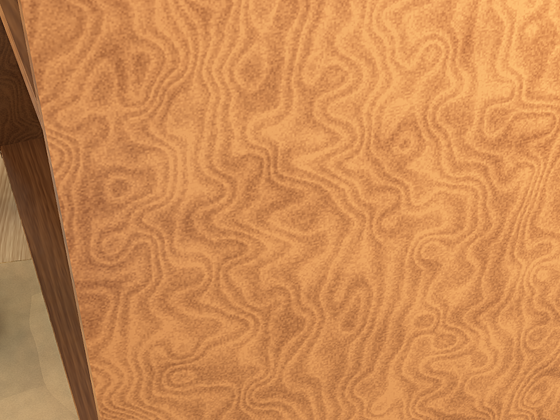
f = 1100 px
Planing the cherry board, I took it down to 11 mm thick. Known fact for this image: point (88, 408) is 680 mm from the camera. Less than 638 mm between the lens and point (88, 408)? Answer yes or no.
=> No
